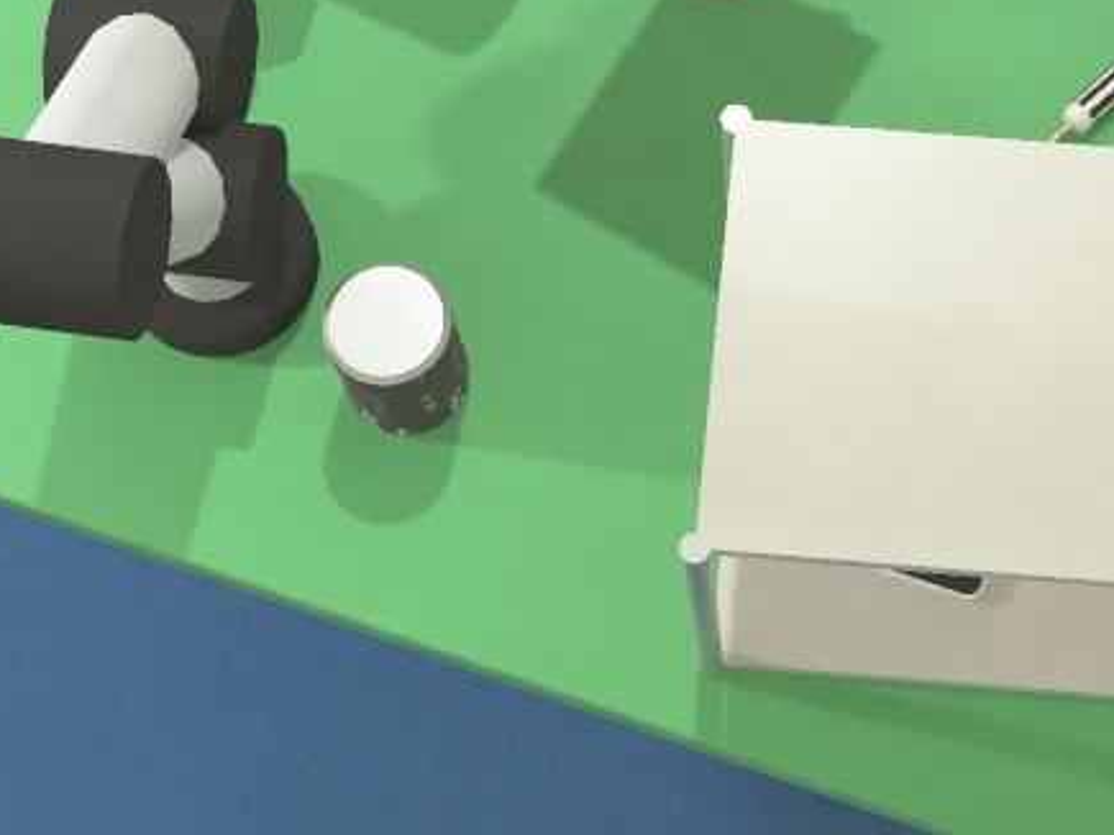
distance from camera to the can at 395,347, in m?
1.71
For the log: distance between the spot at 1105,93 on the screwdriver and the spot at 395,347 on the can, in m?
0.47
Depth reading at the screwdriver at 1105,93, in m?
1.87
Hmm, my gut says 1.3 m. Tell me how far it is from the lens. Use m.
1.87
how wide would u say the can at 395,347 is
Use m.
0.07
